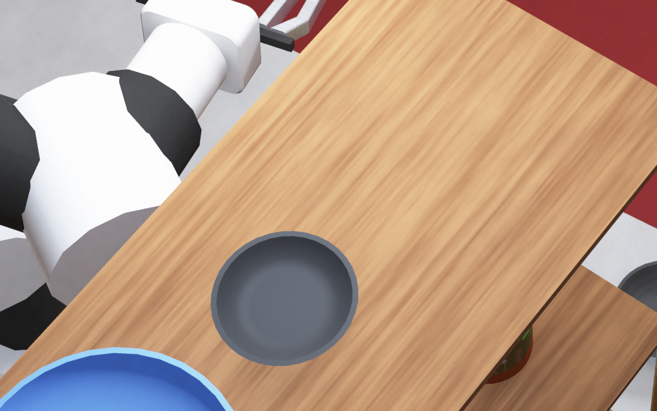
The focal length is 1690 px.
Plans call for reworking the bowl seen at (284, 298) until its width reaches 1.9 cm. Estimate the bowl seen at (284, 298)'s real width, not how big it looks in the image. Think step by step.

Depth ≈ 85.6 cm
Endpoints: (211, 298), (358, 298)
Size in pixels = 358 - 211 = 147 px
Real size = depth × size in pixels / focal length = 85.6 × 147 / 1690 = 7.4 cm
